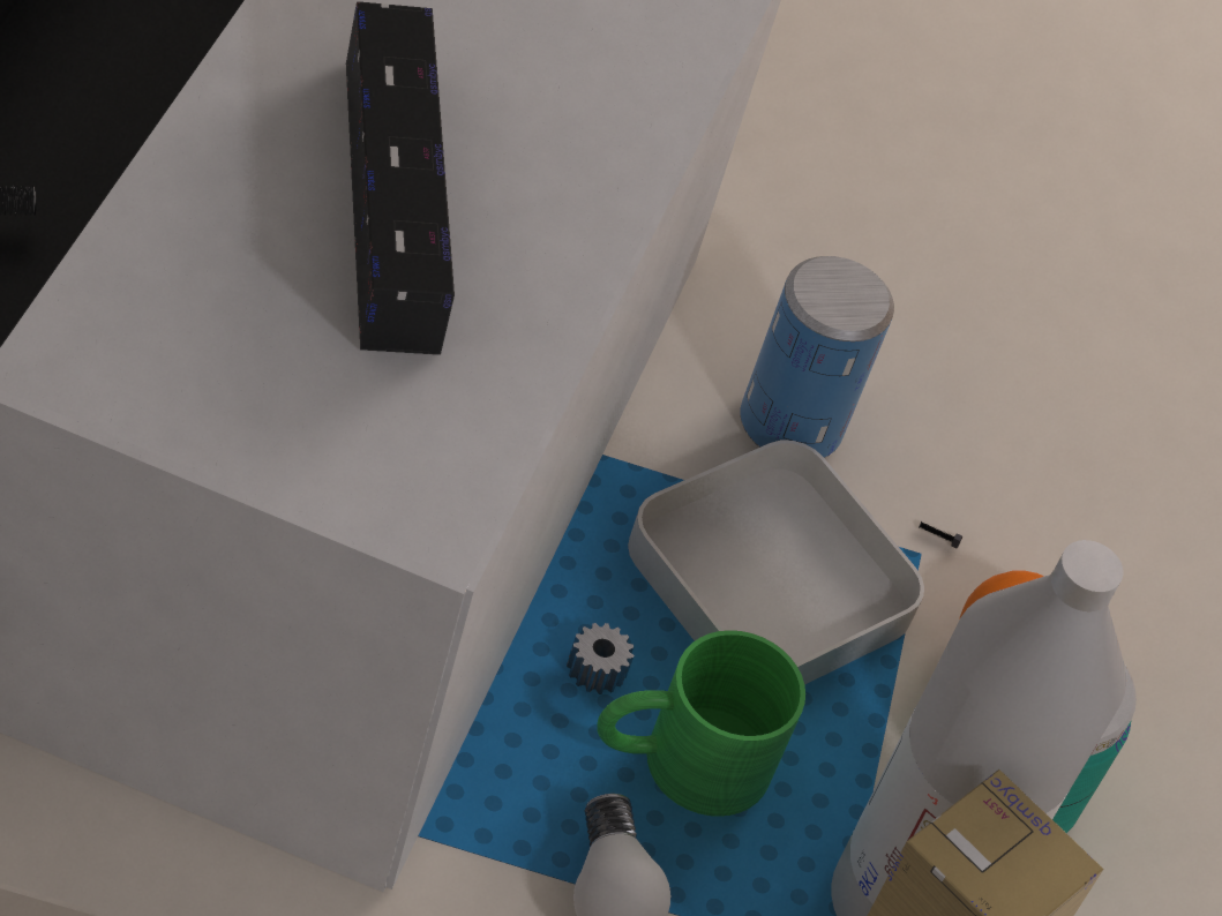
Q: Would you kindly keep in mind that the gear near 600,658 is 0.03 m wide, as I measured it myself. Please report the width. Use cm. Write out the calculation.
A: Real size ≈ 3.0 cm (from the question)
Answer: 3.0 cm
